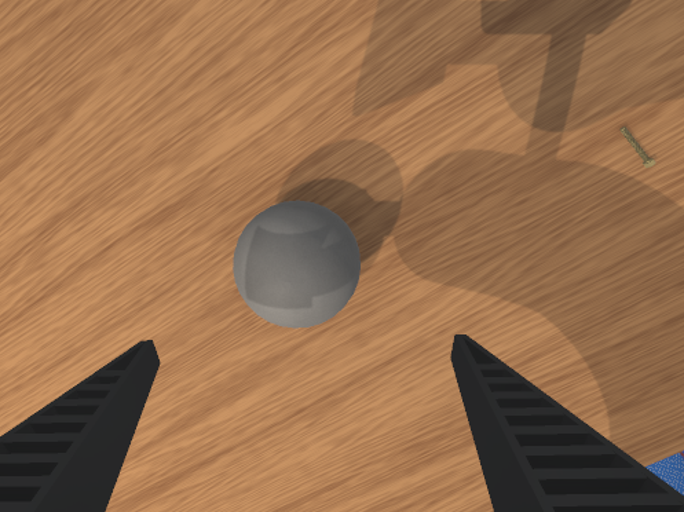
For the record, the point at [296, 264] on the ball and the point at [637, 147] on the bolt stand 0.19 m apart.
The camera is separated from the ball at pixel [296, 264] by 0.169 m.
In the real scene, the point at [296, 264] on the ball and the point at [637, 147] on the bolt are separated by 0.19 m, point to point.
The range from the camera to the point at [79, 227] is 0.234 m.
